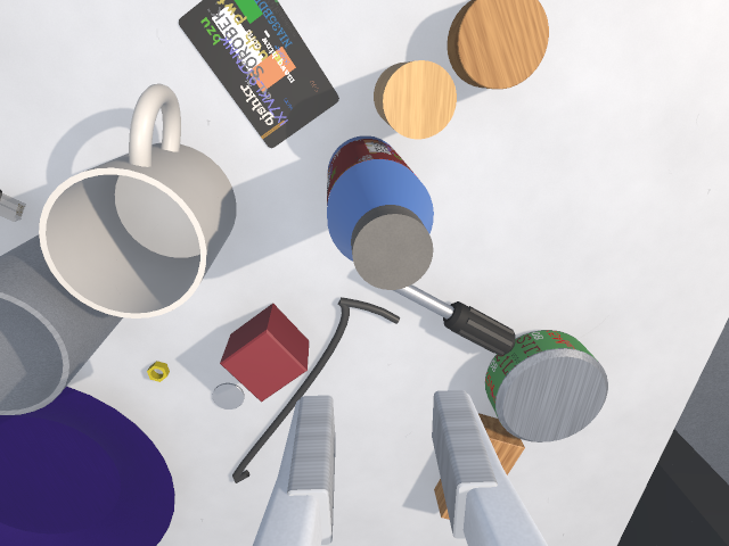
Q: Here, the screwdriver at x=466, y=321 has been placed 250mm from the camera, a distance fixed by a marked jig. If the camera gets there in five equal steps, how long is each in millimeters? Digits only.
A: 50
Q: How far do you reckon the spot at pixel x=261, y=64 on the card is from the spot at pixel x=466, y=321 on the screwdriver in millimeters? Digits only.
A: 159
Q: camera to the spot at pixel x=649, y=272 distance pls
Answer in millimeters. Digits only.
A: 264
